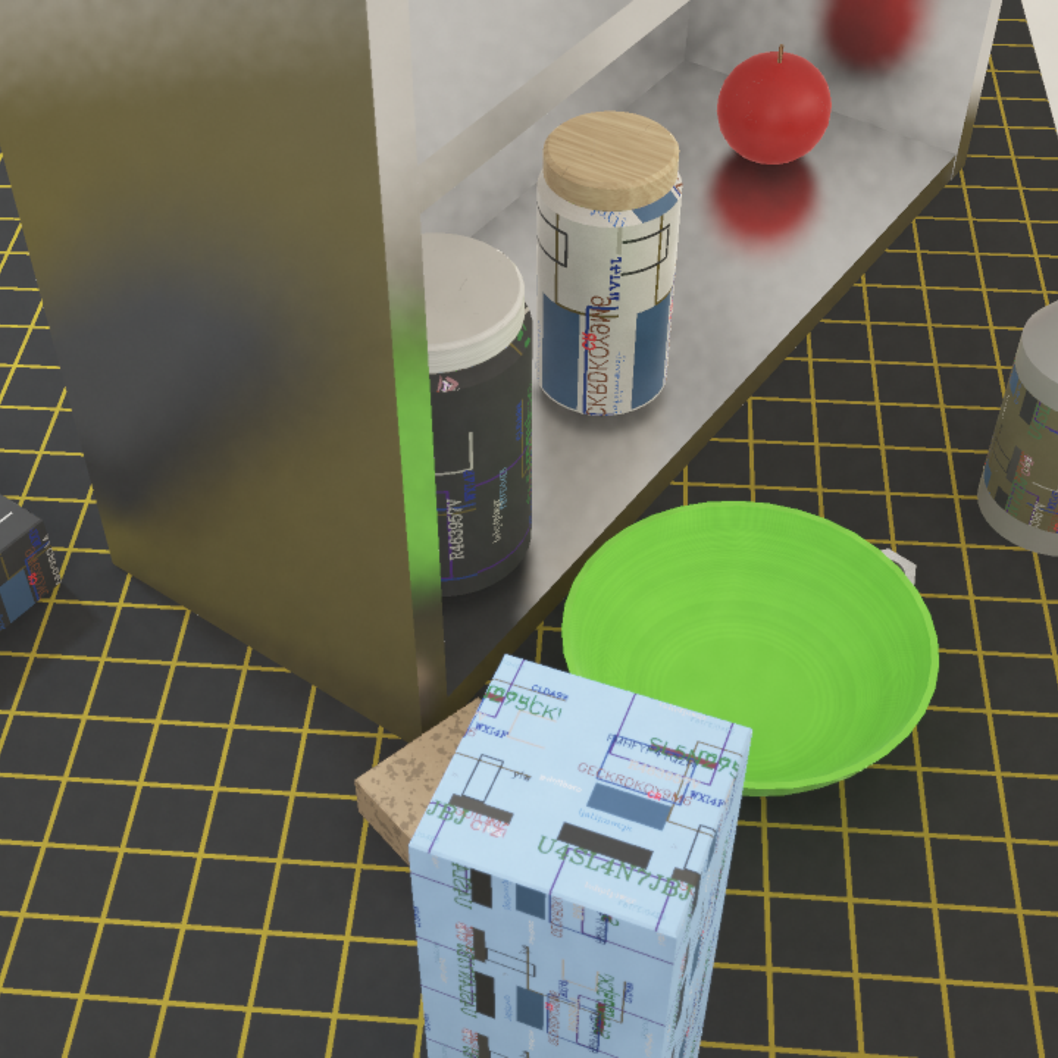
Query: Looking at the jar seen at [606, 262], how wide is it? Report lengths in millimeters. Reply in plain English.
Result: Around 63 mm across.
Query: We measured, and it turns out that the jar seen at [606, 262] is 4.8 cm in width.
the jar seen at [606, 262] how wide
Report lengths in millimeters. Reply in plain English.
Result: I'll go with the given 48 mm.
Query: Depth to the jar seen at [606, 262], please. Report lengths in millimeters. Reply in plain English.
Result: The depth is 558 mm.
